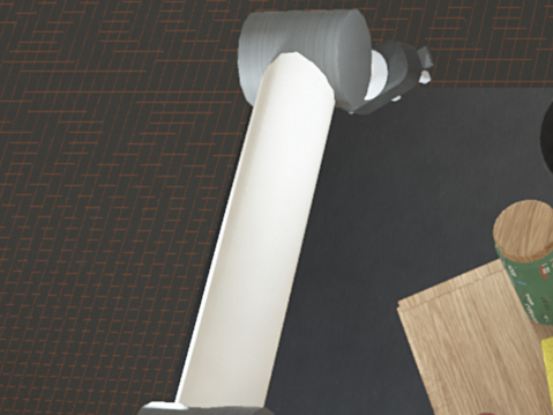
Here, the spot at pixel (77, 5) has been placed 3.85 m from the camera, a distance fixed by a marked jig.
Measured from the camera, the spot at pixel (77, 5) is 3.85 m away.
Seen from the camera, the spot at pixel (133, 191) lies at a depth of 3.6 m.
